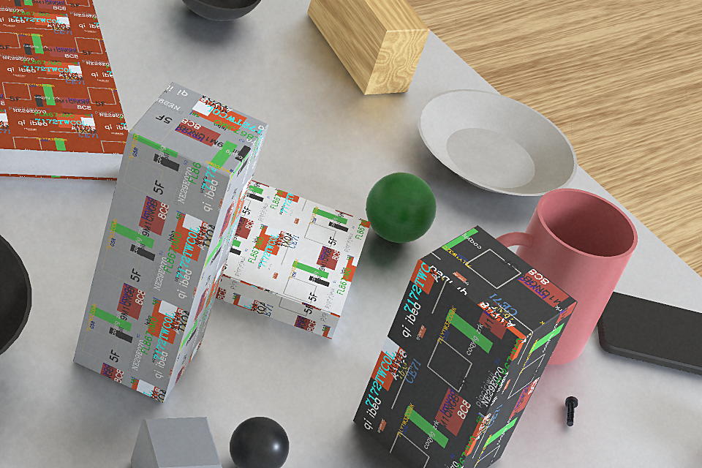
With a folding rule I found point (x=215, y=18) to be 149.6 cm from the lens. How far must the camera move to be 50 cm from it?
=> That would be 99.6 cm.
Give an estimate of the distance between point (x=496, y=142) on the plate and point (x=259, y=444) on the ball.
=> Straight line: 49.3 cm.
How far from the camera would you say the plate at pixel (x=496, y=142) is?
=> The depth is 148.3 cm.
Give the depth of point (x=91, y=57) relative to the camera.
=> The camera is 136.9 cm from point (x=91, y=57).
